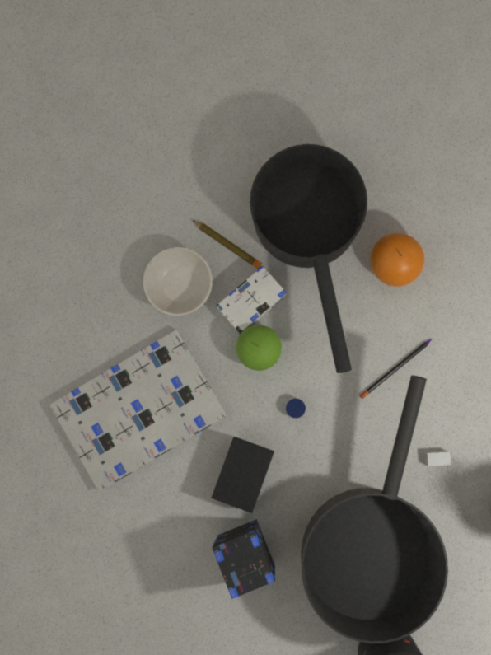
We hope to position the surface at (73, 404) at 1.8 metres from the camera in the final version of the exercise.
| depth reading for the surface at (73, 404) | 1.35 metres |
